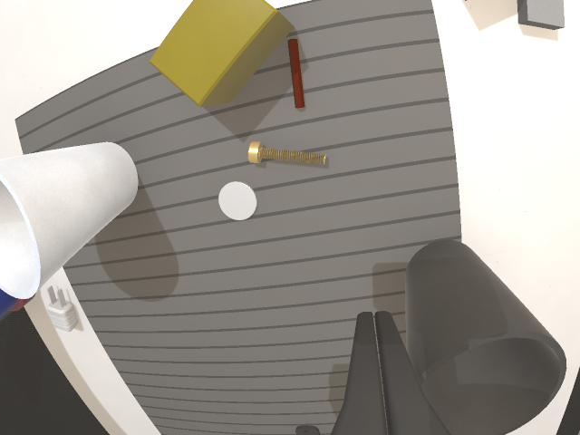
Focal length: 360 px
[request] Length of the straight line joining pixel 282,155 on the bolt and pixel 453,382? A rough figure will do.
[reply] ~15 cm
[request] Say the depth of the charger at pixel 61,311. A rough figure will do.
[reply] About 26 cm from the camera.
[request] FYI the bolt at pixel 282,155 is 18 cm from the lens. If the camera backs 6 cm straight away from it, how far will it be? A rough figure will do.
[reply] Going by the figure you gave, it's 24 cm.
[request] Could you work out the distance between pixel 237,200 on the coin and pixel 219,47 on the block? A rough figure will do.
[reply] I get 9 cm.
